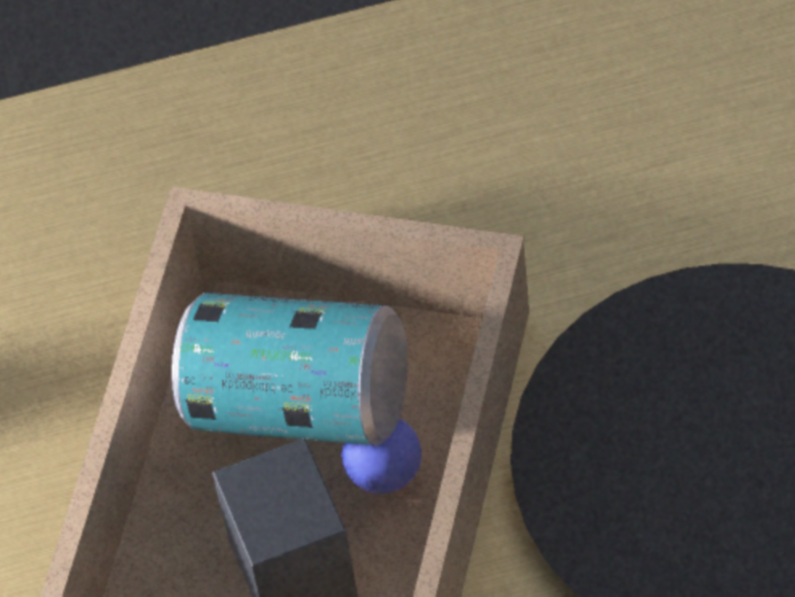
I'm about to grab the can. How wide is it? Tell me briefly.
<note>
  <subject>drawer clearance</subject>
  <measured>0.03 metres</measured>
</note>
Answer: Close to 0.07 metres.
